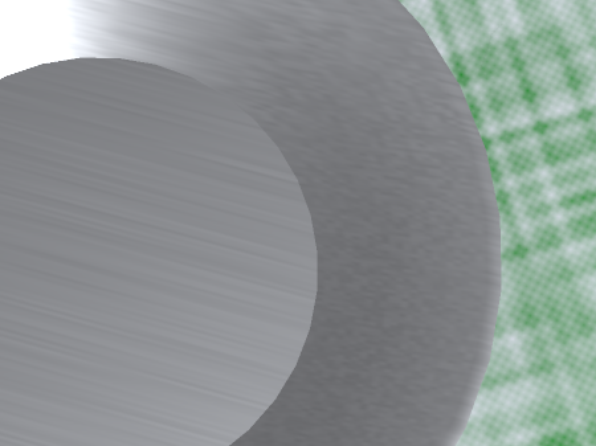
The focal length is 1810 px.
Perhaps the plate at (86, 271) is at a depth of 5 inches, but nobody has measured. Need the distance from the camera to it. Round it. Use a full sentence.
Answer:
The camera is separated from the plate at (86, 271) by 16 inches.
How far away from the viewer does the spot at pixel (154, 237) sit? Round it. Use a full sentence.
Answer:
The scene depth at the spot at pixel (154, 237) is 16 inches.
